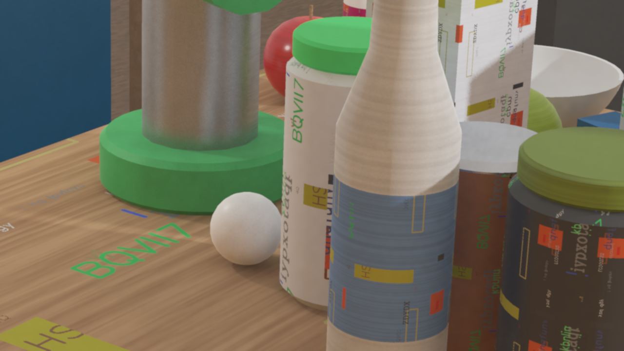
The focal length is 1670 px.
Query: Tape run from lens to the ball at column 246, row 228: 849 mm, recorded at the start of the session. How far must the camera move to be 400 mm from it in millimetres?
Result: 449
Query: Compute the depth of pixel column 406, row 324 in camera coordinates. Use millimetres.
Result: 706
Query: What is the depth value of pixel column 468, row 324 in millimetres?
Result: 765
